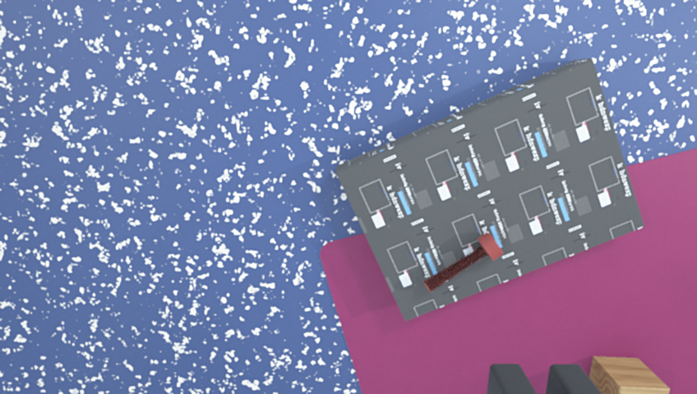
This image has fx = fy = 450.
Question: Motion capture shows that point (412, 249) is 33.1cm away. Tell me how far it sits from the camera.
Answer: The stated value is 33.1cm.

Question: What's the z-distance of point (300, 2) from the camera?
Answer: The depth is 31.6cm.

